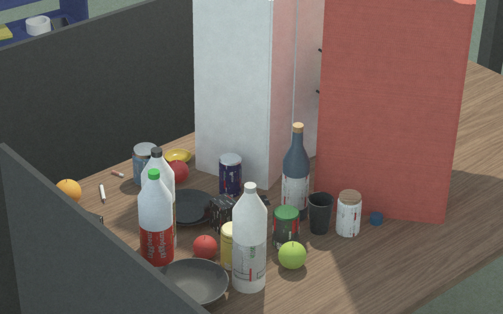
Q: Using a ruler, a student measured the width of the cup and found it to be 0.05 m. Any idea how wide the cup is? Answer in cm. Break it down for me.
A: True size = 5.0 cm (from the question)
So the width is 5.0 cm.
